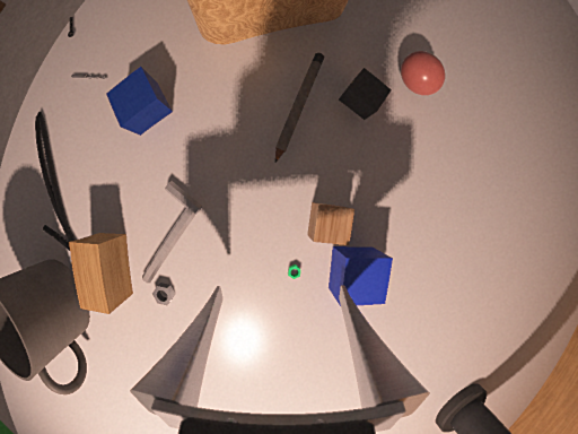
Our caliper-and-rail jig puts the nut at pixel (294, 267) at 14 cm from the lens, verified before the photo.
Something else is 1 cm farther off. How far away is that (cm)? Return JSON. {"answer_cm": 15}
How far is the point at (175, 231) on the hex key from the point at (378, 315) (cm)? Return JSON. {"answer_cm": 14}
